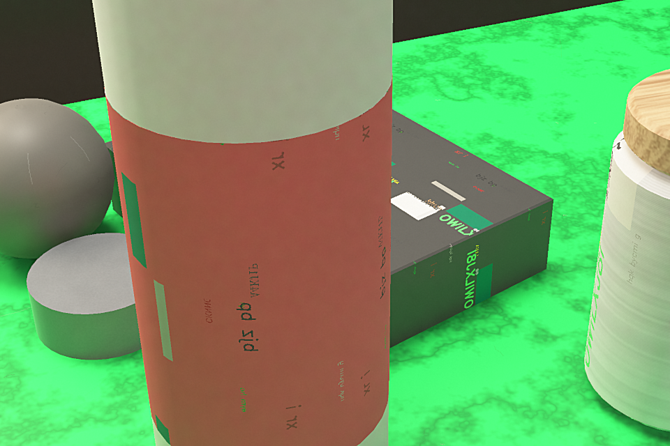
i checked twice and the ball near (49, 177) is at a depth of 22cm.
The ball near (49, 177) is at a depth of 22cm.
